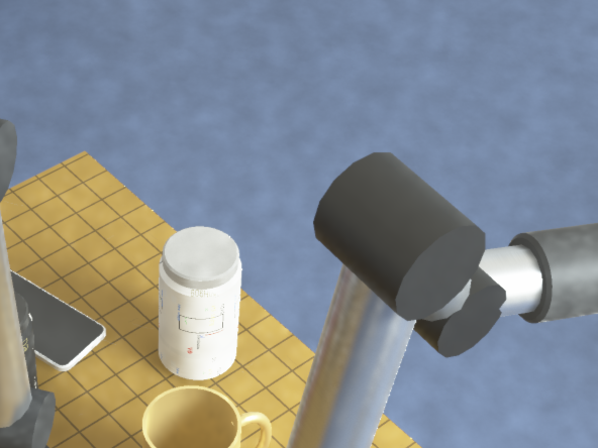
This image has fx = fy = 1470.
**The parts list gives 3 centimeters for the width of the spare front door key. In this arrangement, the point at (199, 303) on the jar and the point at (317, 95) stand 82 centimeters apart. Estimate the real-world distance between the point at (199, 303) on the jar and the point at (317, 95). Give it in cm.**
82

